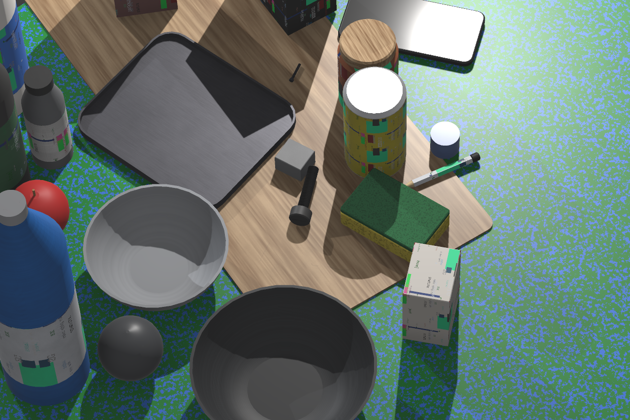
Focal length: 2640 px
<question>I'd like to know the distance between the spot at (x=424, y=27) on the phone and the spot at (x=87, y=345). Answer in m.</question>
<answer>about 0.53 metres</answer>
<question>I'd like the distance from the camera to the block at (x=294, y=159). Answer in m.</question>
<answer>about 2.8 metres</answer>
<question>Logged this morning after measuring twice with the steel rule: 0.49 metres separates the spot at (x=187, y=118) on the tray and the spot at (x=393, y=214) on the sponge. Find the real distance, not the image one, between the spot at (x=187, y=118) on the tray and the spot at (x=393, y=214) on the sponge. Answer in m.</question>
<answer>0.49 metres</answer>
